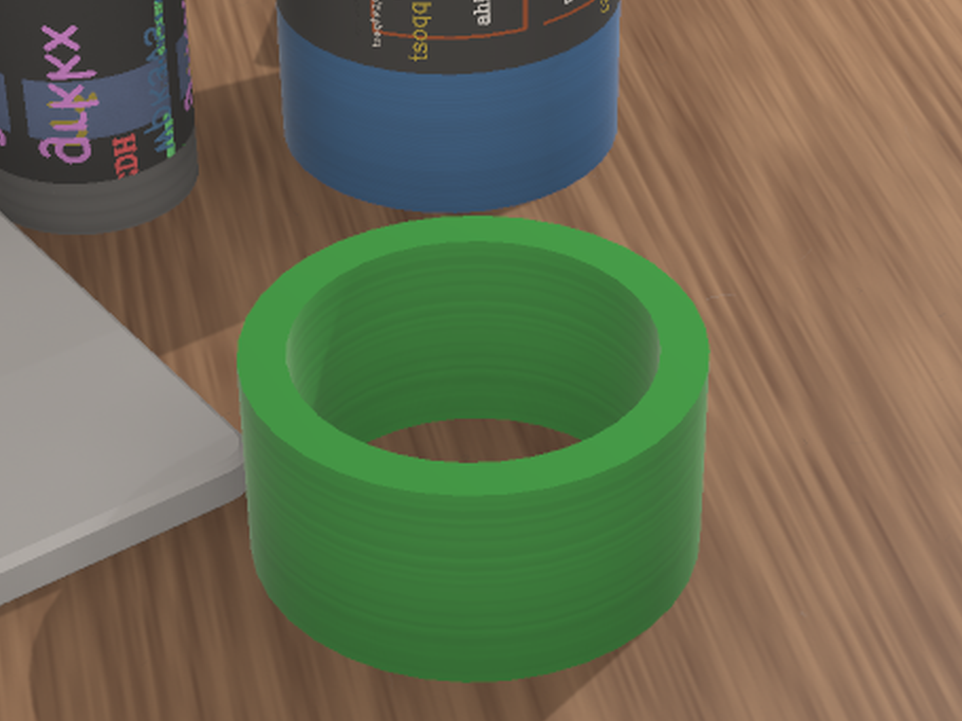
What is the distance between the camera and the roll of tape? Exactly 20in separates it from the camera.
20in
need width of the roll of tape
4in
